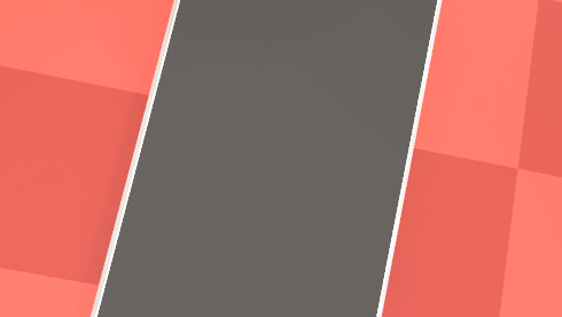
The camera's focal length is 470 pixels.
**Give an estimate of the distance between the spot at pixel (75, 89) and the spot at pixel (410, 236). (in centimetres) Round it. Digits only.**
11

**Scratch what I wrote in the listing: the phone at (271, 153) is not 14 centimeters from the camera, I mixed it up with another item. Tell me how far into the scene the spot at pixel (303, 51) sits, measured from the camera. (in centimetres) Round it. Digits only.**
13

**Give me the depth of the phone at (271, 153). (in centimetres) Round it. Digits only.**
13

